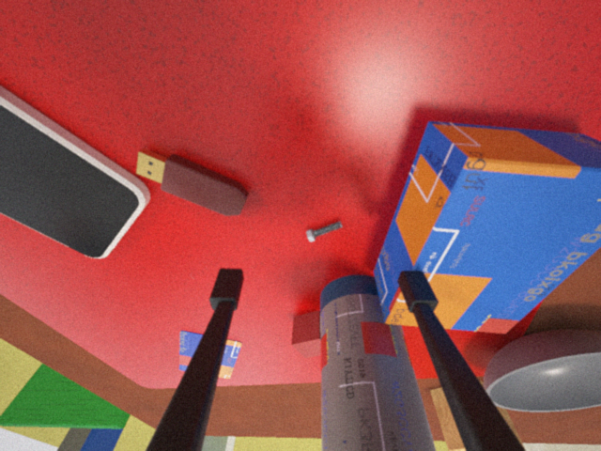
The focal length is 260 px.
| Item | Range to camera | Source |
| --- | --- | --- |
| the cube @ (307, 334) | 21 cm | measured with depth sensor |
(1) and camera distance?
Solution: It's 21 cm away.
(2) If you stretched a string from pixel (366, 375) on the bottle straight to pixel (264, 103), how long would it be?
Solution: 14.7 cm
